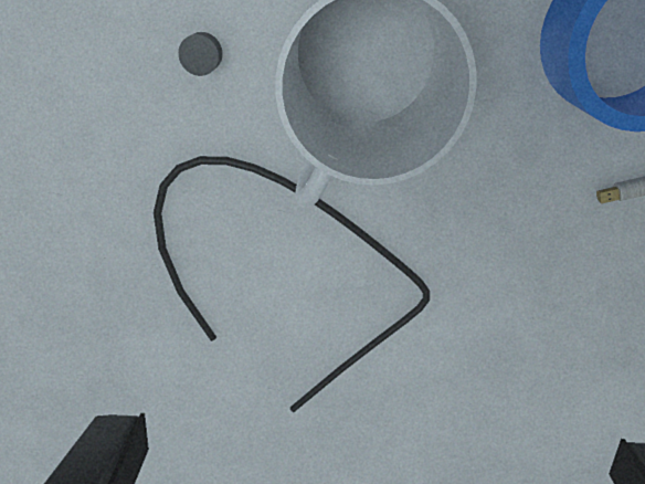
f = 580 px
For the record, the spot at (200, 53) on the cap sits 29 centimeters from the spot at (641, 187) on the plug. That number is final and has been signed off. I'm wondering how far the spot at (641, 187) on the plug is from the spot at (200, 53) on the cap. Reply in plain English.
Between the spot at (200, 53) on the cap and the spot at (641, 187) on the plug, the distance is 29 centimeters.

